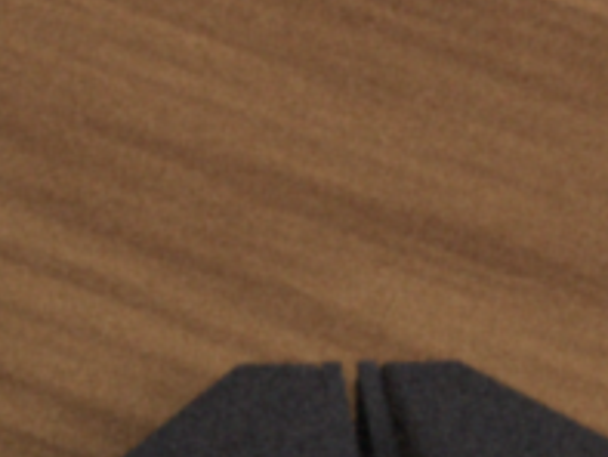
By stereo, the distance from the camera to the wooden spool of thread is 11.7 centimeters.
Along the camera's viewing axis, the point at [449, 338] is 10.8 centimeters out.
